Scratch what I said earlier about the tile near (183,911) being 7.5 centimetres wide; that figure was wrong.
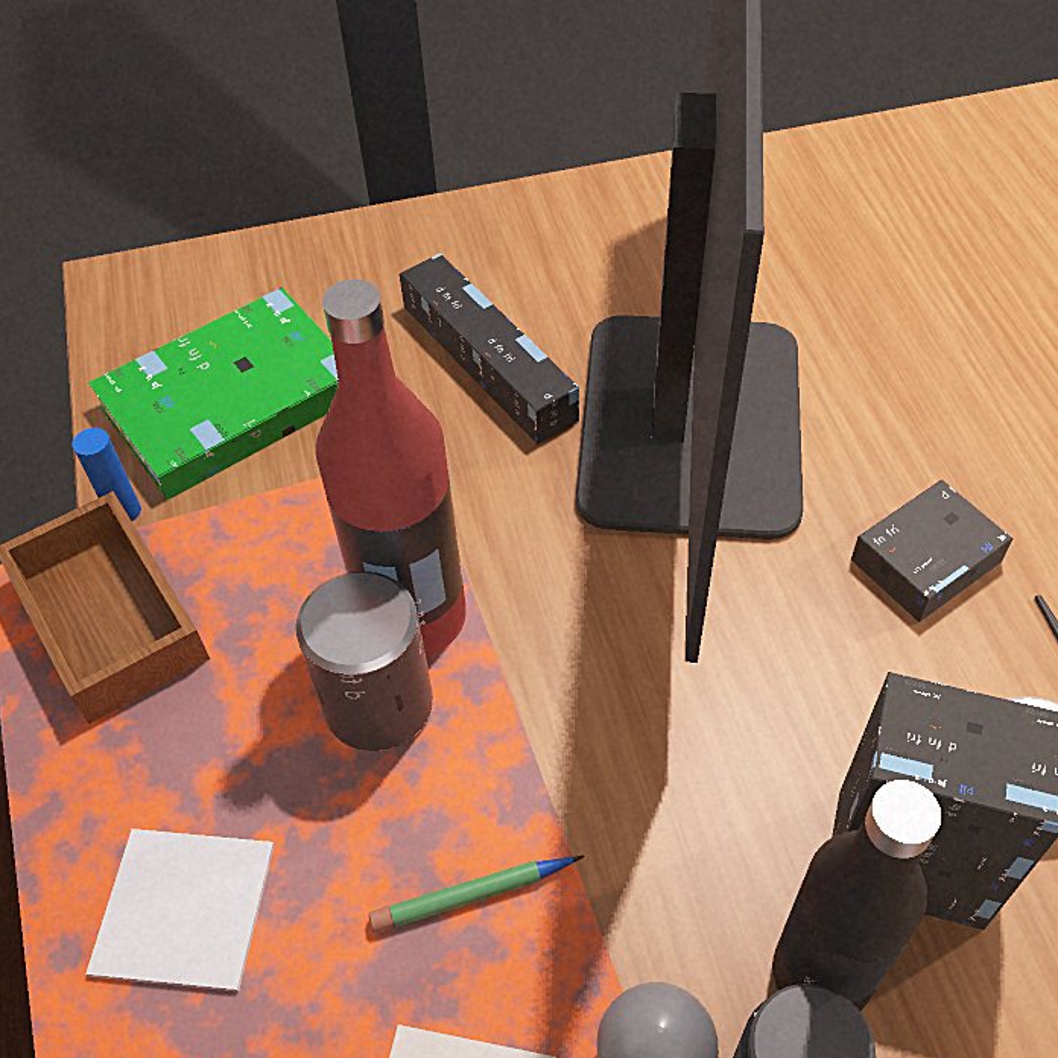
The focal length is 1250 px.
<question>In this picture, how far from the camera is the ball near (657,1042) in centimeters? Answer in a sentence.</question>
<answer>The camera sees the ball near (657,1042) at a depth of 65.7 centimetres.</answer>
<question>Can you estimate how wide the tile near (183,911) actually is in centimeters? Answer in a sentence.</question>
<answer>The tile near (183,911) measures 9.1 centimetres across.</answer>
